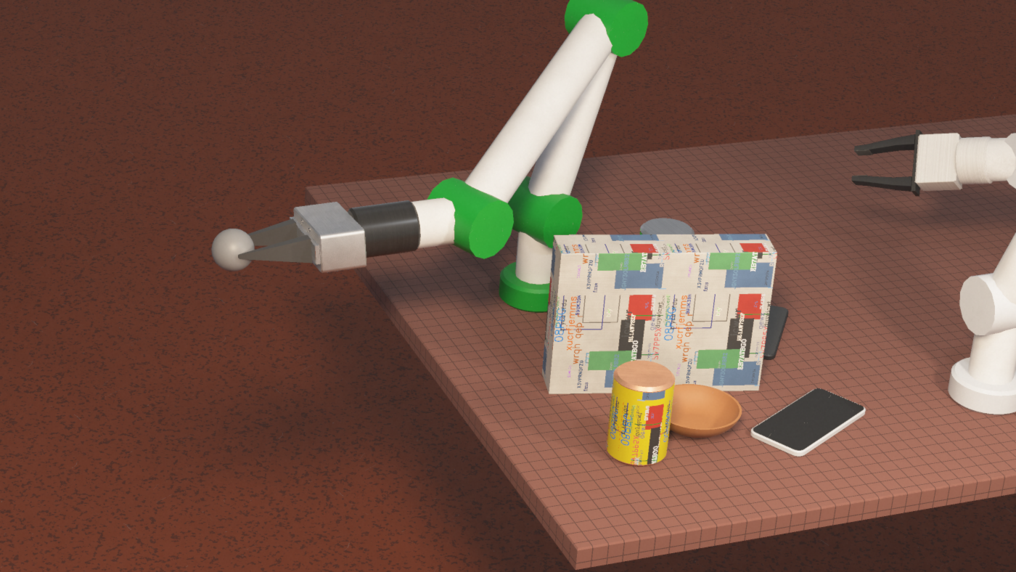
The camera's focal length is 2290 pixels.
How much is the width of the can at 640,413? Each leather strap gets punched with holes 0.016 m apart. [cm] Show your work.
Distance from the camera ≈ 274.5 cm
Edge pixels: (609, 410), (671, 416)
Span in pixels = √((671 - 609)² + (416 - 410)²) = 62 px
True span = distance from the camera · span in pixels / focal length = 274.5 · 62 / 2290 = 7.4 cm
